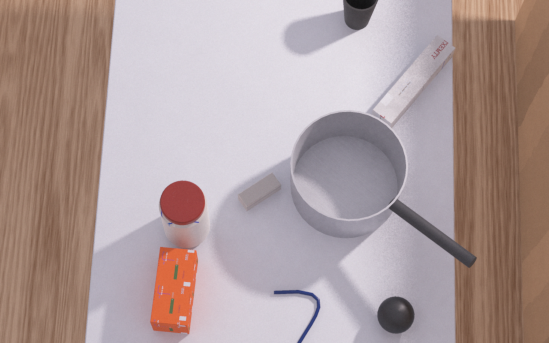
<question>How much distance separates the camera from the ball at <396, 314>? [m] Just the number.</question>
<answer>2.1</answer>
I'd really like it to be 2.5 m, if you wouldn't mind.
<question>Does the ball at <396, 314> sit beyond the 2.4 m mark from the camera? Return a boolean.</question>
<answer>false</answer>
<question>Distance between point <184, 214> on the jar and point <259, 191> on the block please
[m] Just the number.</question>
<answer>0.2</answer>
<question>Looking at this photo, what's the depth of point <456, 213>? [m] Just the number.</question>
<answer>3</answer>
